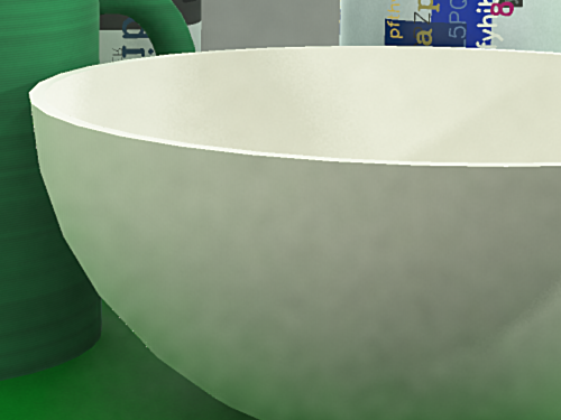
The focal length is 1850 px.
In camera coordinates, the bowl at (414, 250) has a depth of 0.3 m.
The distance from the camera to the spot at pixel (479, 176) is 0.29 m.
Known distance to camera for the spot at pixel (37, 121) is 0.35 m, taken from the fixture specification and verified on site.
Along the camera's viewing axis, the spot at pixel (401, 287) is 0.3 m out.
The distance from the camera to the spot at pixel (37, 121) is 0.35 m.
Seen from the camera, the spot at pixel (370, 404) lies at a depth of 0.32 m.
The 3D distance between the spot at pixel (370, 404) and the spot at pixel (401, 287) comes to 0.03 m.
